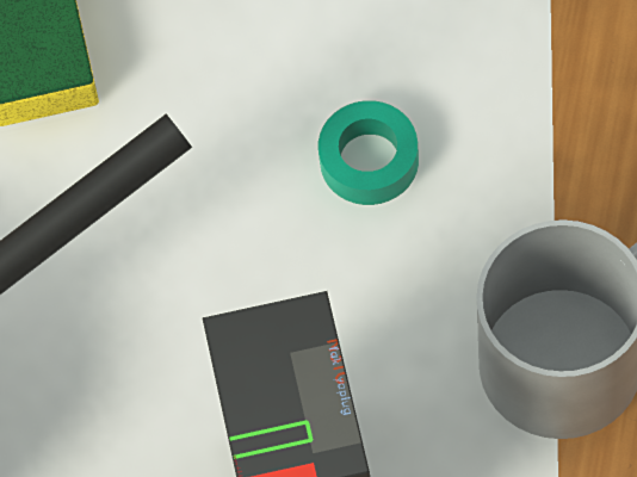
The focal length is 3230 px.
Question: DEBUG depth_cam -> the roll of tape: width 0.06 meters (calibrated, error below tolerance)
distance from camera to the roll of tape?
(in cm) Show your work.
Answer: Real size = 6.0 cm (given)
Opposite edges: (319, 152), (418, 152)
Apparent size = 418 - 319 = 99 px
Depth = focal length * real size / apparent size = 3230 * 6.0 / 99 = 195.8 cm
